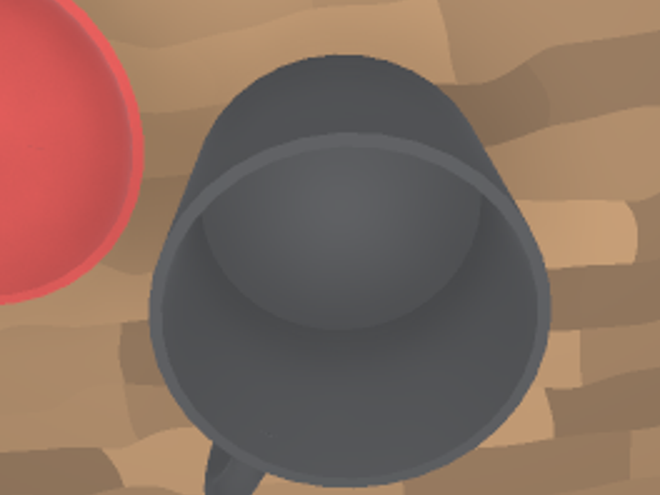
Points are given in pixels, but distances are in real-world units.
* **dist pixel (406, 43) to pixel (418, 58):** 0.6 cm
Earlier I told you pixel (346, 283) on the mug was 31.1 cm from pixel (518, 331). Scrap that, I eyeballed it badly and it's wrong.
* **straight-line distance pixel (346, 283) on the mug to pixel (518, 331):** 7.7 cm
